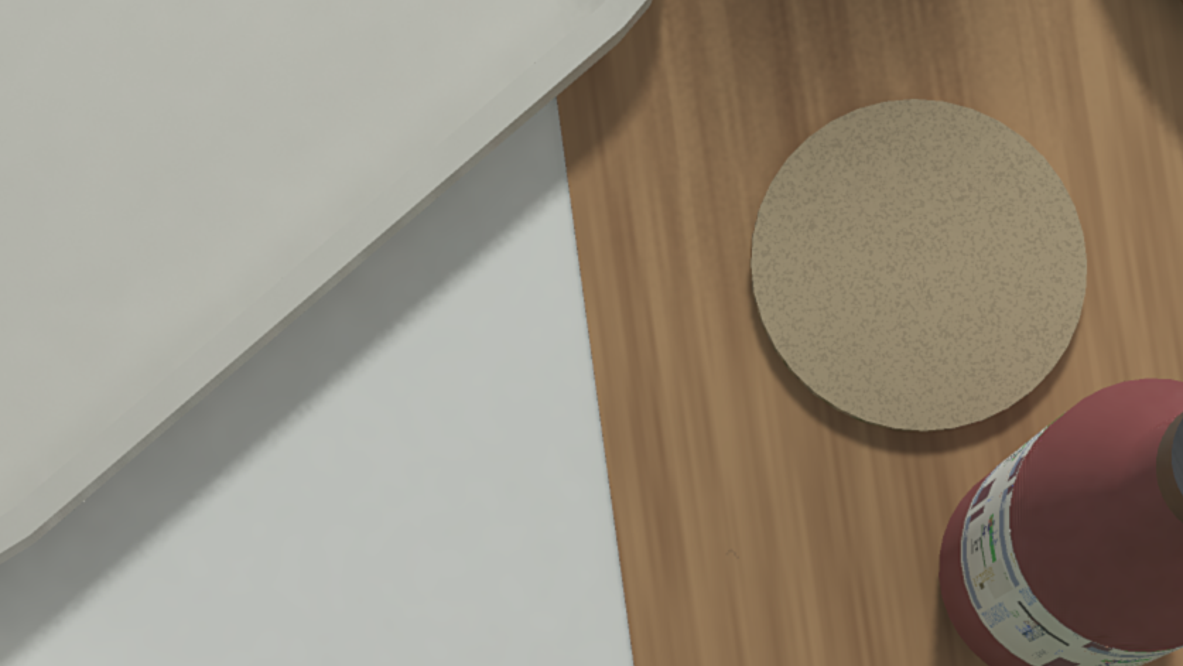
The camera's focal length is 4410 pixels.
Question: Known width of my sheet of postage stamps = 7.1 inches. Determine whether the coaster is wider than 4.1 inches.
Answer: nope

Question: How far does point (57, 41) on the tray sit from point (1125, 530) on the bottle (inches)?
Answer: ~13 inches

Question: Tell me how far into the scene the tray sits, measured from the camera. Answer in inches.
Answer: ~45.2 inches

